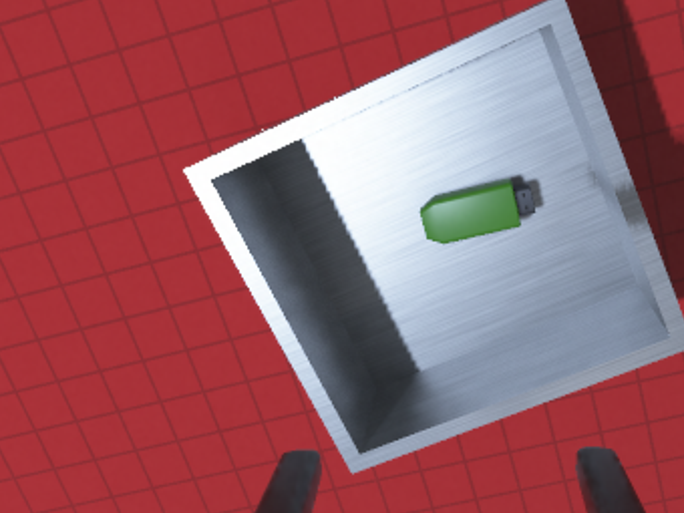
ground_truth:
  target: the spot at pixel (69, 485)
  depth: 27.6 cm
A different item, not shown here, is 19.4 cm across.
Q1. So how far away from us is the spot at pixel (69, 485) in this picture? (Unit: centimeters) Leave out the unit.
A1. 27.6

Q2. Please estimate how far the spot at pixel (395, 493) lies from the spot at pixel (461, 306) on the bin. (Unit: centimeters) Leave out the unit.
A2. 7.4

